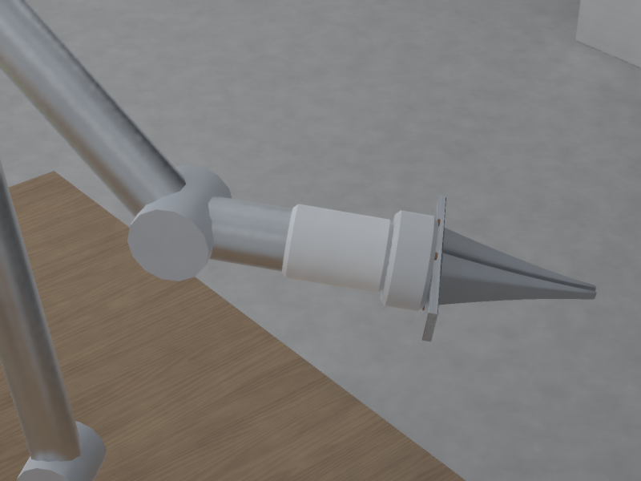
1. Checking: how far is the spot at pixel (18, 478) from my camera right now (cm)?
102
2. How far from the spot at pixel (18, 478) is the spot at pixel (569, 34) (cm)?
290
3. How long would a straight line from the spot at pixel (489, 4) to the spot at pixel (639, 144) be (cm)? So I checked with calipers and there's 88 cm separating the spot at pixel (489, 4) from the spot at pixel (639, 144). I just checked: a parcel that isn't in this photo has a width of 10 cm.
88
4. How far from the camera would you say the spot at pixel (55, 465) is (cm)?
102
